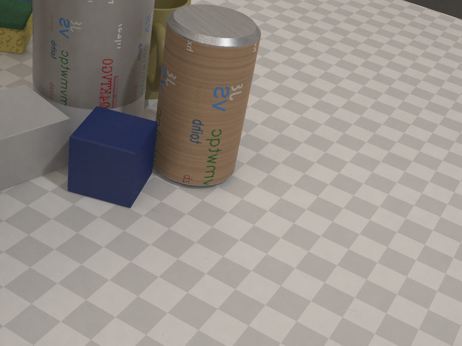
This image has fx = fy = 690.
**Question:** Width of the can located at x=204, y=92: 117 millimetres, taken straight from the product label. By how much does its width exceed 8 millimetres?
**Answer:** Going by the figure you gave, it's 109 millimetres.

